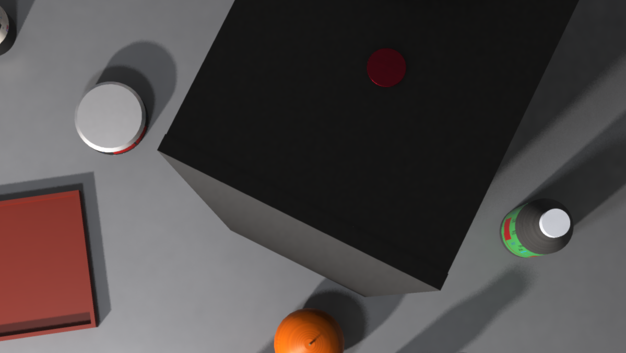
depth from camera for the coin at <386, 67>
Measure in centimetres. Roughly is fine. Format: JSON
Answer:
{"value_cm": 67}
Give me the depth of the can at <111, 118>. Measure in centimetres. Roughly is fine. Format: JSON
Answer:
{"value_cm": 137}
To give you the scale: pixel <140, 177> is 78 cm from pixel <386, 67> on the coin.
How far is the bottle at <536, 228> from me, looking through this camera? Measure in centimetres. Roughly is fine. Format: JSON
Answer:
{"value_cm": 126}
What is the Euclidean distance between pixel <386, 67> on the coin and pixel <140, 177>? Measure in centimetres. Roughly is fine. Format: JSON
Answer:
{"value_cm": 78}
